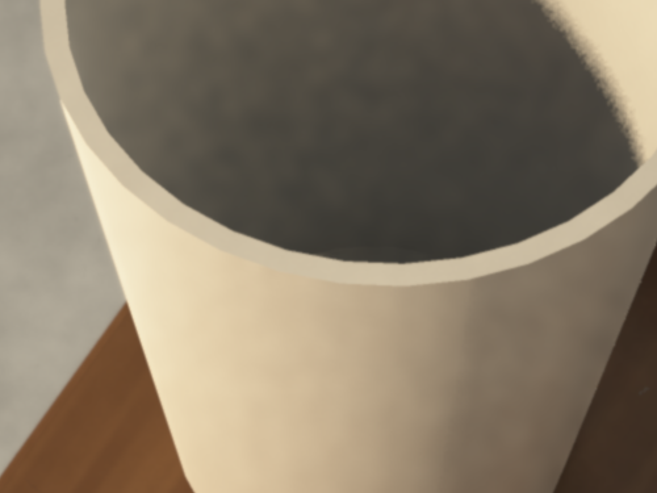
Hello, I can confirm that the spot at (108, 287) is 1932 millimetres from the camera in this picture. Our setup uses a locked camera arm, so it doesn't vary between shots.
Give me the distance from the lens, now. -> 1932 millimetres.
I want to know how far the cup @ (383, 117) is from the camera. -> Roughly 611 millimetres.
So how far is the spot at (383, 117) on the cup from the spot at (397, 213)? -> Roughly 27 millimetres.
